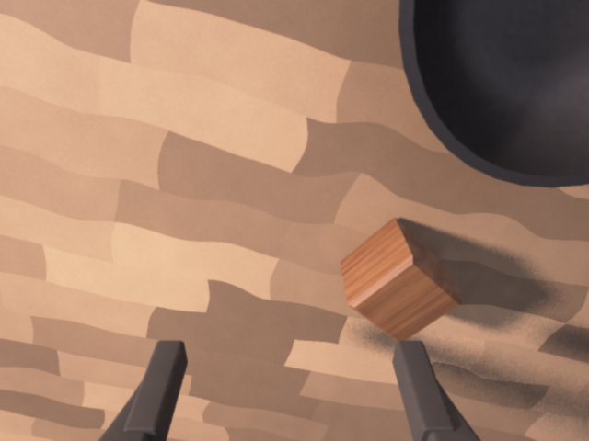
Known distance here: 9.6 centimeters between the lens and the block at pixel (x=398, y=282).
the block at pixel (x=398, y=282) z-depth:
9.6 centimeters
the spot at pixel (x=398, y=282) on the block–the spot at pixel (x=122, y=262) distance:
8.2 centimeters
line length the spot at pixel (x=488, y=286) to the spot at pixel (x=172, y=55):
11.3 centimeters
